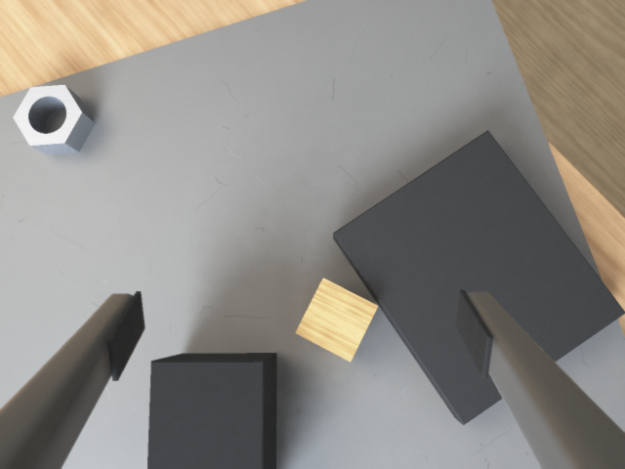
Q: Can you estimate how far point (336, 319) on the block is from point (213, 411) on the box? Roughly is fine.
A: Approximately 8 centimeters.
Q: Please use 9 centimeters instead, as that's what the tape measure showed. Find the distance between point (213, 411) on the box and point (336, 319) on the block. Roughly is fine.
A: The stated value is 9 centimeters.
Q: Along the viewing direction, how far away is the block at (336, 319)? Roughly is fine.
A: It's 34 centimeters away.
